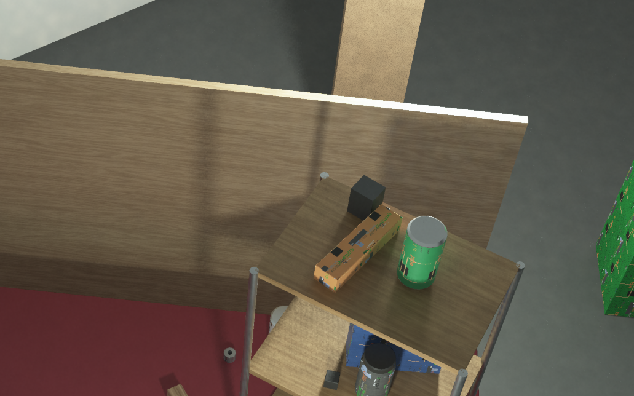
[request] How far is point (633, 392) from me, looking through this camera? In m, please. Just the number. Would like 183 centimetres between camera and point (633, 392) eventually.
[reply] 3.54
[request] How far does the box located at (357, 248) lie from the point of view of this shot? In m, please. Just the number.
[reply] 1.91
